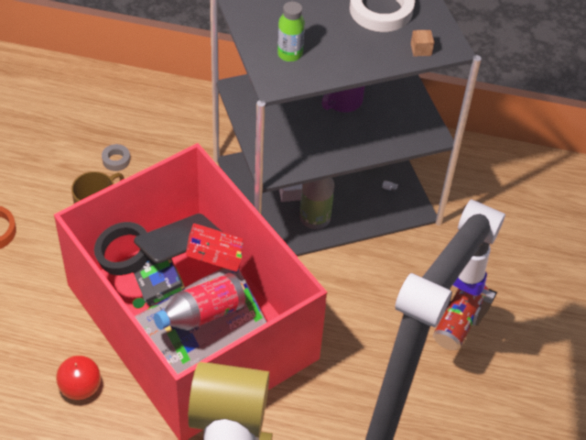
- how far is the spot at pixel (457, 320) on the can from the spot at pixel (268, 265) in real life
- 0.35 m.
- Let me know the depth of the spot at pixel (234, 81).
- 2.22 m.
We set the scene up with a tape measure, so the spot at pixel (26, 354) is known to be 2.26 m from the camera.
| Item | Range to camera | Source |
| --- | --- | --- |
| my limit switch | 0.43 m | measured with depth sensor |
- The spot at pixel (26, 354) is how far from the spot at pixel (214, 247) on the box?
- 0.44 m.
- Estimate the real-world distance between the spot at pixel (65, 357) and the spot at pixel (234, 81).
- 0.65 m.
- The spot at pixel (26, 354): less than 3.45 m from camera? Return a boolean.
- True
